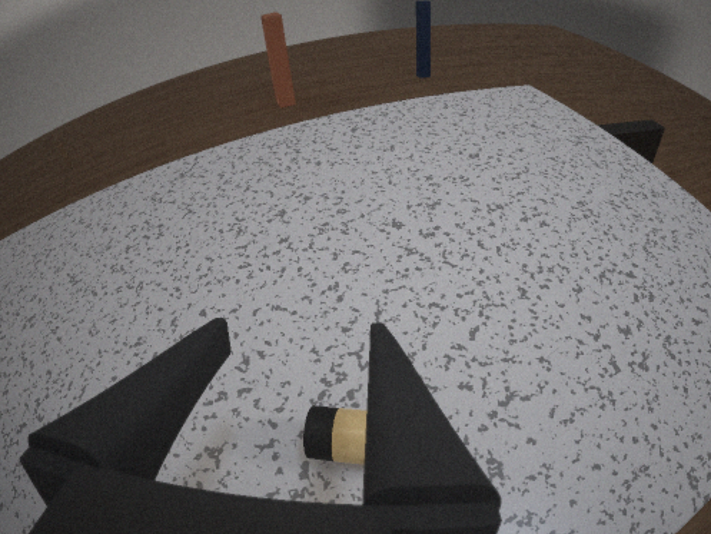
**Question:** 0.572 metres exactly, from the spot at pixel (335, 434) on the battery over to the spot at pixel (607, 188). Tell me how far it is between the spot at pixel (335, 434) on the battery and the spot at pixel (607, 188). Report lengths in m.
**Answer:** 0.572 metres

